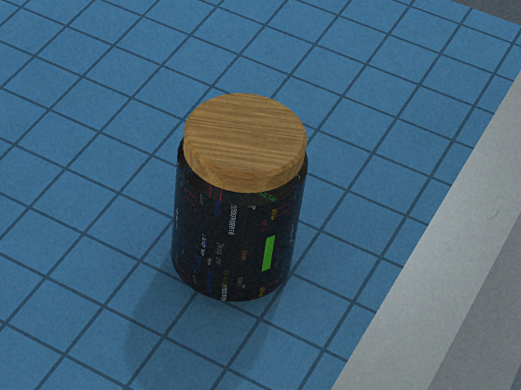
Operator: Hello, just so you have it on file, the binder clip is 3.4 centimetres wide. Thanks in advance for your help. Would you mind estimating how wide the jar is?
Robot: 6.9 centimetres.
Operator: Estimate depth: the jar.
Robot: 63.8 centimetres.
